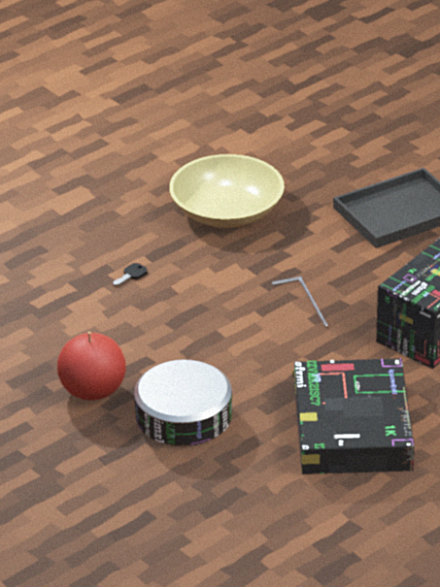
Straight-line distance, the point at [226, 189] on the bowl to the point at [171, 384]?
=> 1.2ft or so.
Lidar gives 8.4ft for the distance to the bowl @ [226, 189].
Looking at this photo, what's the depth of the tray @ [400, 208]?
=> 8.3ft from the camera.
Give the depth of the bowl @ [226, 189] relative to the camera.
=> Based on your figure, 8.4ft.
